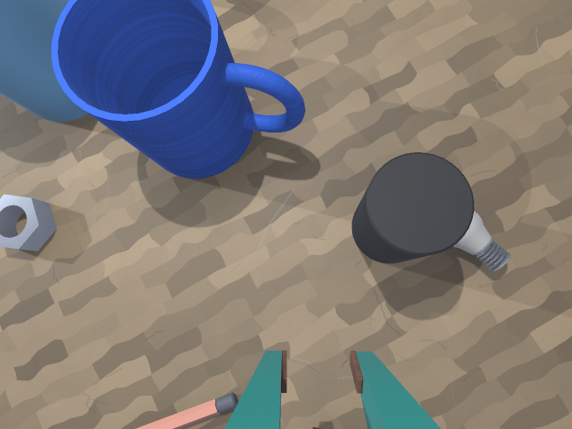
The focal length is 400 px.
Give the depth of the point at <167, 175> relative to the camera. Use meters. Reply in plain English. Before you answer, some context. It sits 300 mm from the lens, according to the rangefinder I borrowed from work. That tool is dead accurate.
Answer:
In camera coordinates, the point at <167, 175> has a depth of 0.3 meters.
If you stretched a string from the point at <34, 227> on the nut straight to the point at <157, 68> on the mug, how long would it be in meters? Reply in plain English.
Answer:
Taking depth into account, the point at <34, 227> on the nut and the point at <157, 68> on the mug are 0.142 meters apart.
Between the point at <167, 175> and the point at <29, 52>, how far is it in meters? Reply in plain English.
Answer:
Taking depth into account, the point at <29, 52> and the point at <167, 175> are 0.112 meters apart.
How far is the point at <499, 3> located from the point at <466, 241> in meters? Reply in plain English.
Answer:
The vector from the point at <499, 3> to the point at <466, 241> has a length of 0.189 meters.
